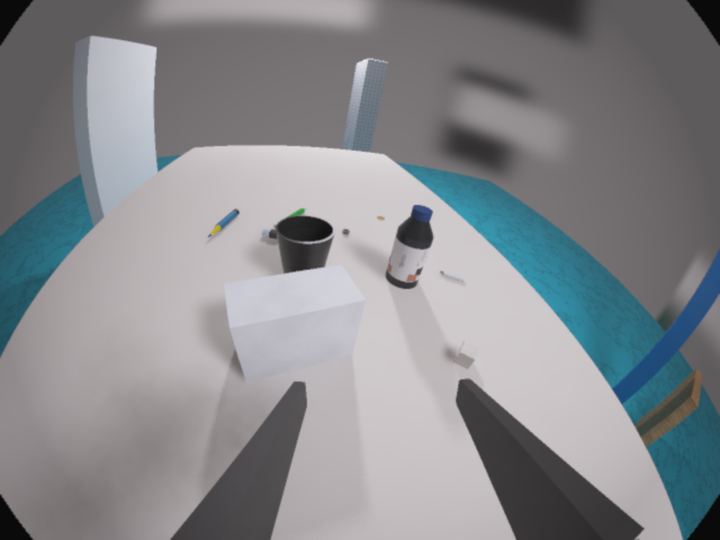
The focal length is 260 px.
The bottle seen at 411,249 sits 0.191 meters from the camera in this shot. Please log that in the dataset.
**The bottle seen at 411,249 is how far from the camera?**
0.191 meters

